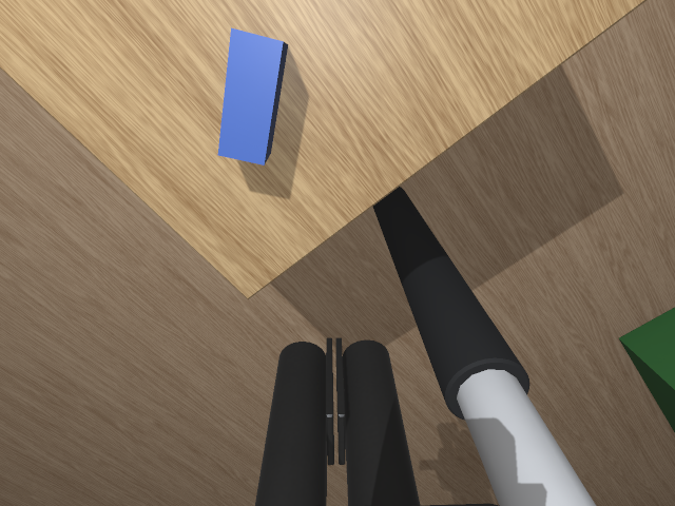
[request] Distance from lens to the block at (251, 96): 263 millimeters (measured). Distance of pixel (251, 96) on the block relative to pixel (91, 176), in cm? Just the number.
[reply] 87.3
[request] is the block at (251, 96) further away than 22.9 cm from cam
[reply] yes
